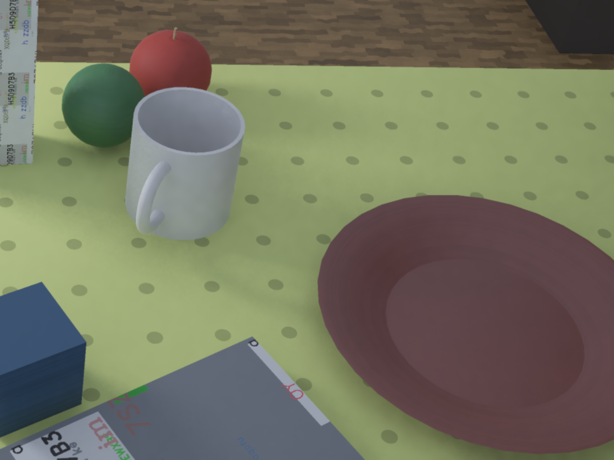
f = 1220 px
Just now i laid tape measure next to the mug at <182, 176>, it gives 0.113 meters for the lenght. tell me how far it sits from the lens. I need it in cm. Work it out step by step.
True size = 11.3 cm (given)
Endpoints: (170, 238), (194, 88)
Size in the image = √((194 - 170)² + (238 - 88)²) = 152 px
Depth = focal length × true size / size in the image = 1220 × 11.3 / 152 = 90.7 cm
